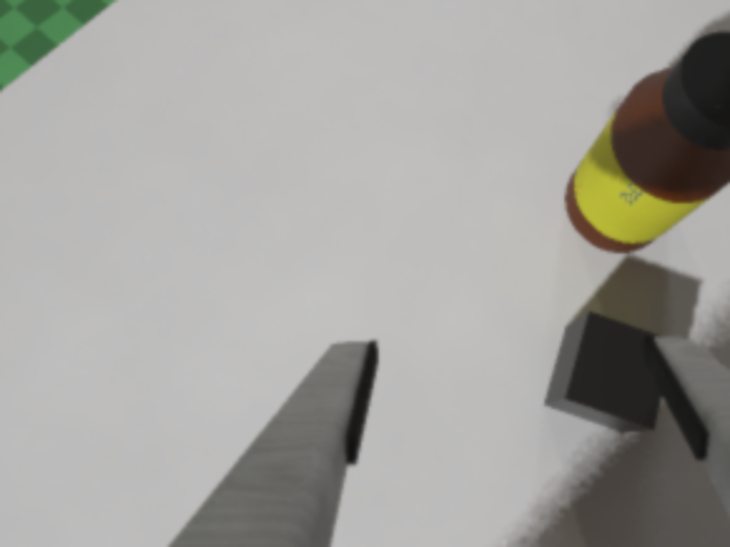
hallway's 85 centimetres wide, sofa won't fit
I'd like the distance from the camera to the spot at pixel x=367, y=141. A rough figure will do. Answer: It's about 28 centimetres away.
